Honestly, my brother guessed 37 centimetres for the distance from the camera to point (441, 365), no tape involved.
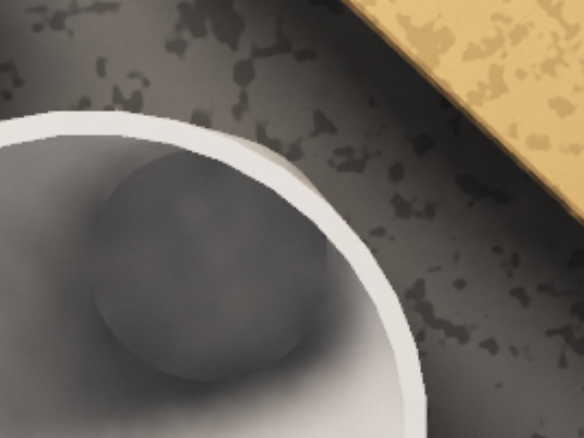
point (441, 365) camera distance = 26.6 centimetres.
